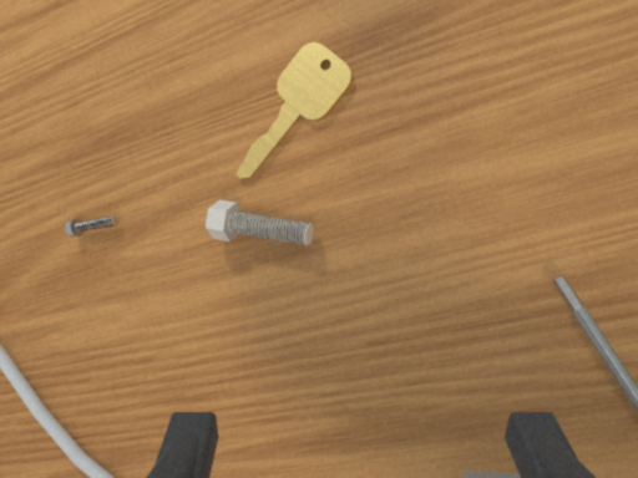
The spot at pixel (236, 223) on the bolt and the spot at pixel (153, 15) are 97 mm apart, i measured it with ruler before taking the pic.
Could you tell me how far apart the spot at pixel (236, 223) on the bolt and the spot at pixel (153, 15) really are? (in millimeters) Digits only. 97
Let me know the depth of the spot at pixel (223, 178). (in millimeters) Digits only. 190
